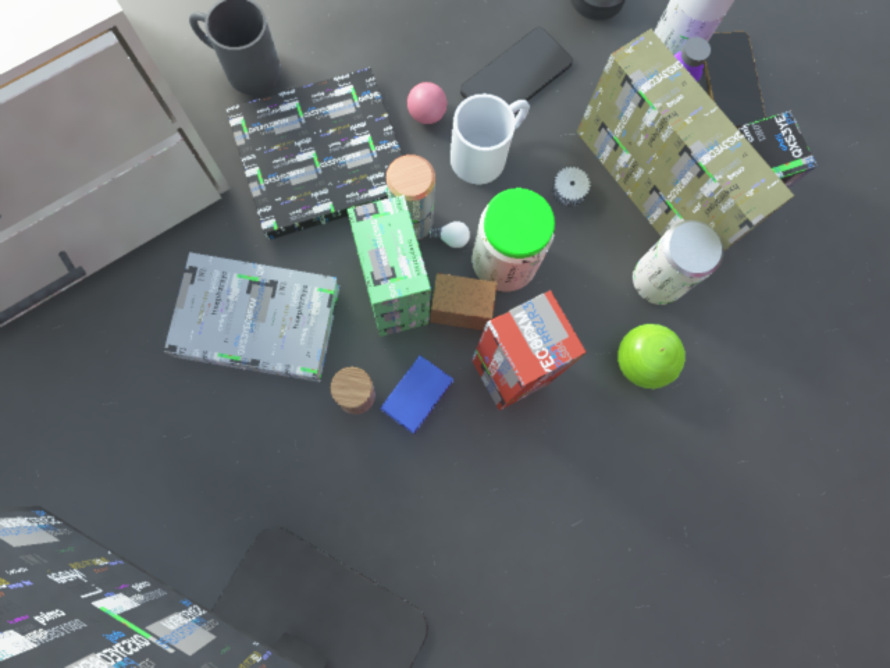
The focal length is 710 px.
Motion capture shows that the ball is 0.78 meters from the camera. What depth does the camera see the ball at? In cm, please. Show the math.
Distance from the camera ≈ 78.0 cm (given)
So the depth is 78.0 cm.
